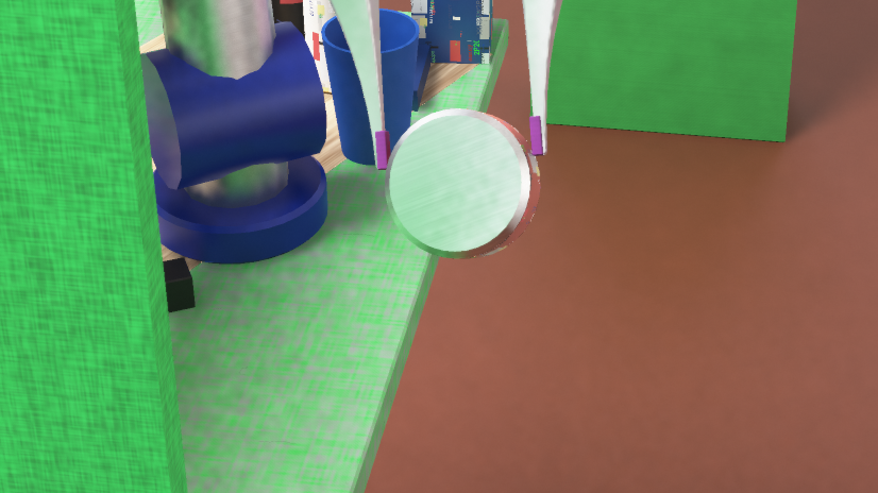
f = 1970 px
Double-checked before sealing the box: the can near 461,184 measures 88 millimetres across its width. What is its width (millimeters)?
88
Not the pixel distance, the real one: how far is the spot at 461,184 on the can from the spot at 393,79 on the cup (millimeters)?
506
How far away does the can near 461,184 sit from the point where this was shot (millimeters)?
1105
